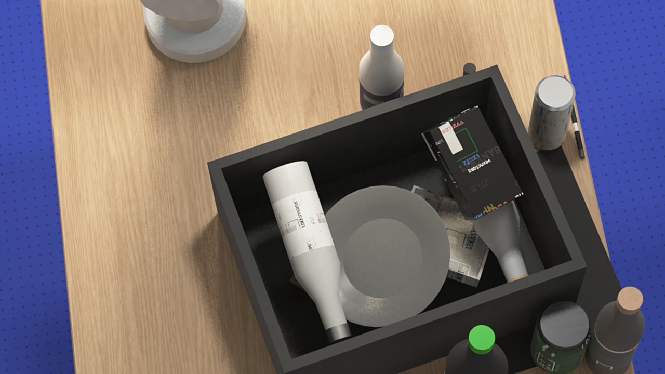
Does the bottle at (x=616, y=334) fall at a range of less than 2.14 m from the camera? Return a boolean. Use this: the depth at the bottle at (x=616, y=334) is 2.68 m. False
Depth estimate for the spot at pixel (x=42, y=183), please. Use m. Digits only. 4.05
